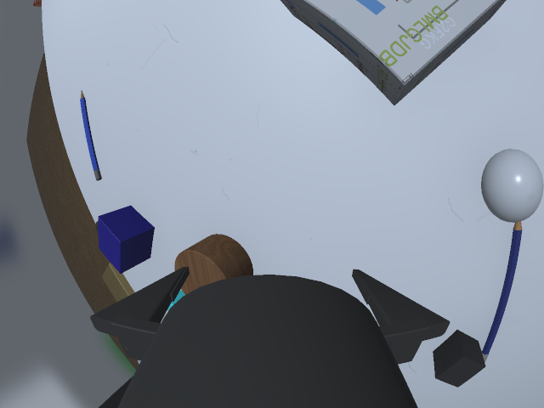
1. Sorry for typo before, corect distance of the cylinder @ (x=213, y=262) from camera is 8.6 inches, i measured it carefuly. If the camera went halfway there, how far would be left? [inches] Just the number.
4.3
